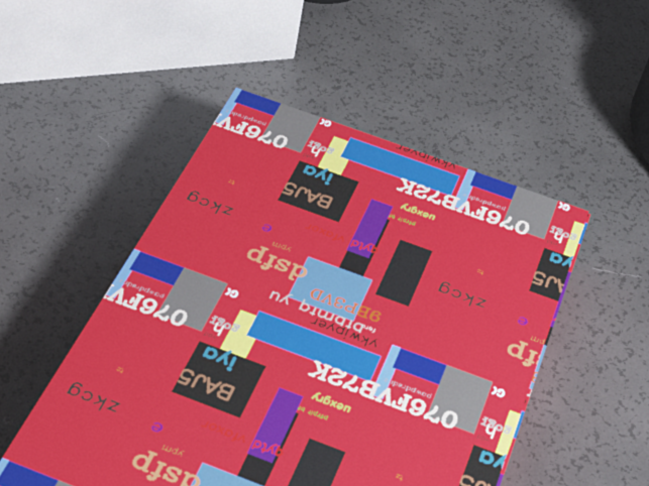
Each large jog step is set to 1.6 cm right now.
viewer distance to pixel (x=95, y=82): 57.8 cm
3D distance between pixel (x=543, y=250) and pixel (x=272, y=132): 10.3 cm
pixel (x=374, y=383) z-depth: 46.2 cm
